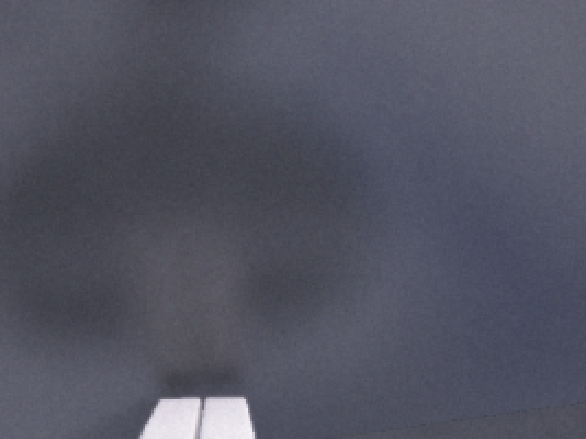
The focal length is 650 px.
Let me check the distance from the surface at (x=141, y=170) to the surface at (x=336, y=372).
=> 4.6 centimeters
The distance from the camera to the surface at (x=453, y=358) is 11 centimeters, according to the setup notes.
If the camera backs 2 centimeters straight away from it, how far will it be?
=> 13 centimeters
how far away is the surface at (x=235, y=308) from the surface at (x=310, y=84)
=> 3.6 centimeters
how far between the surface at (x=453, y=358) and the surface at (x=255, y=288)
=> 3.7 centimeters
